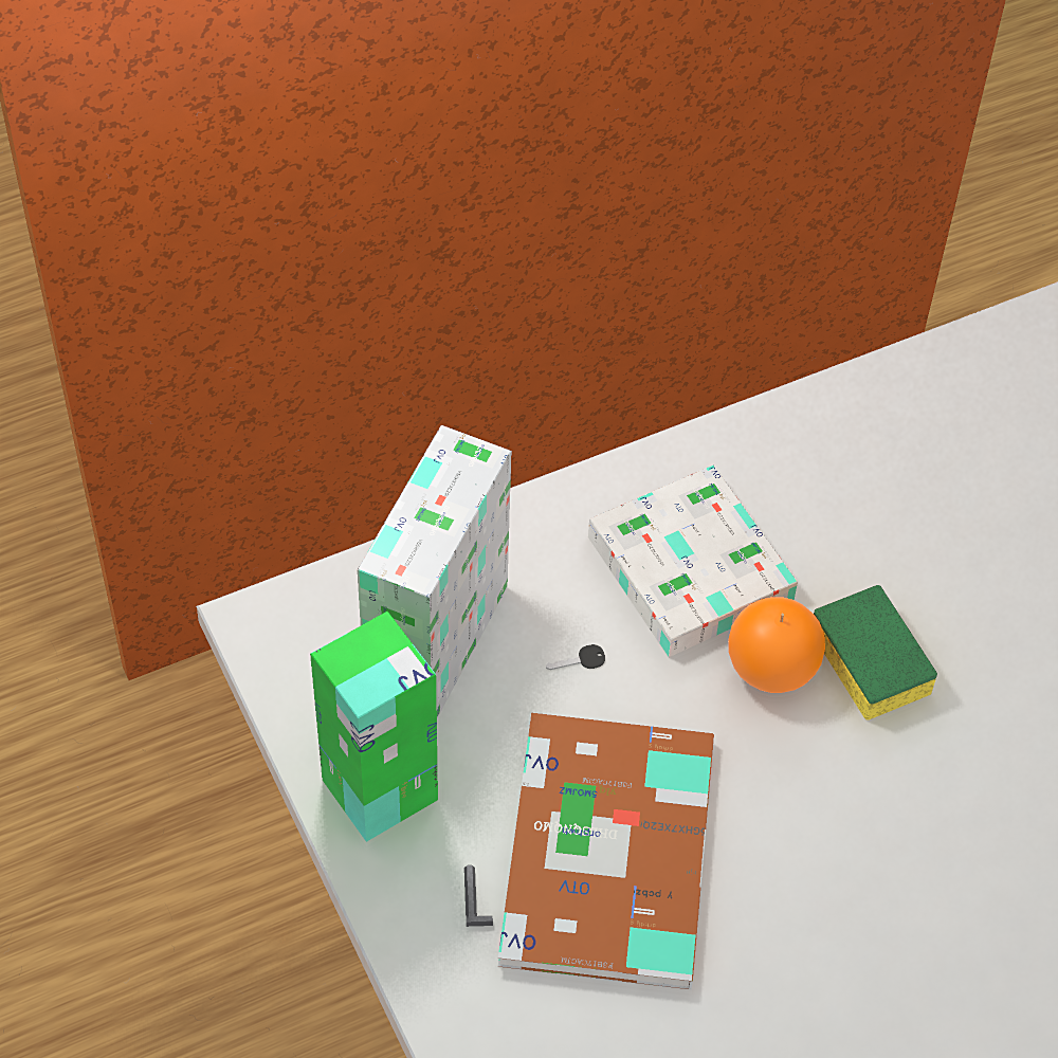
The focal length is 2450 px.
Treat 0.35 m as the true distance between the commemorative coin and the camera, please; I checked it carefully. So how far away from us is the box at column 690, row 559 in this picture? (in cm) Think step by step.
True size ≈ 13.2 cm
Edge pixels: (631, 599), (751, 519)
Apparent size = sqrt((751 - 631)^2 + (599 - 519)^2) = 144 px
Depth = focal length * true size / apparent size = 2450 * 13.2 / 144 = 224.6 cm
